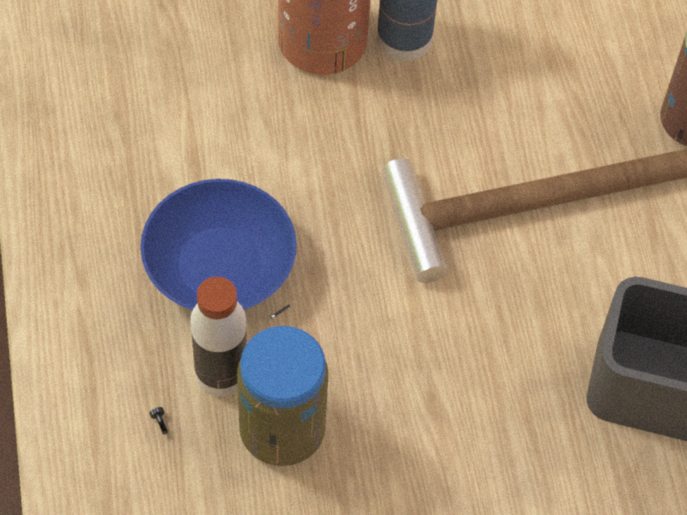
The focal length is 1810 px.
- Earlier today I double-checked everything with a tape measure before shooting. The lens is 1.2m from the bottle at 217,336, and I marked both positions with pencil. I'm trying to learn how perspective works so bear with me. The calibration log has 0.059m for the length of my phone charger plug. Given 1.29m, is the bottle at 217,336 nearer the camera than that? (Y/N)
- Y
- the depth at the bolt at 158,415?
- 1.26m
